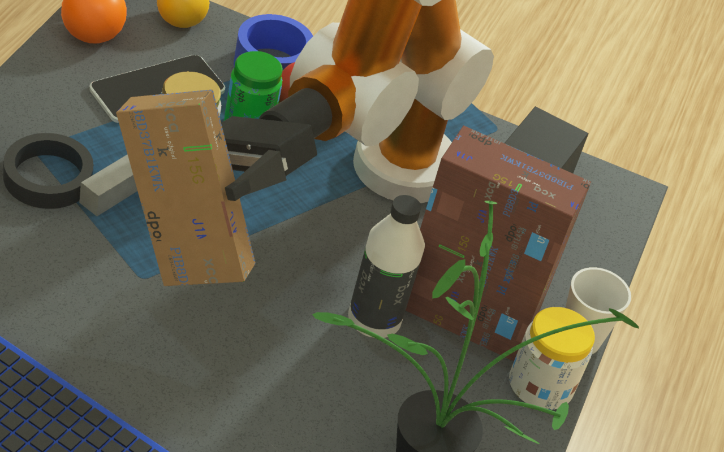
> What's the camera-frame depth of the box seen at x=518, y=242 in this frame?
1.56 meters.
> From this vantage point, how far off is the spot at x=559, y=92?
3.07 meters.
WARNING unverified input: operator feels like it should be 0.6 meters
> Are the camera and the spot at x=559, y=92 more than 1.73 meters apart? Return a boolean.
True
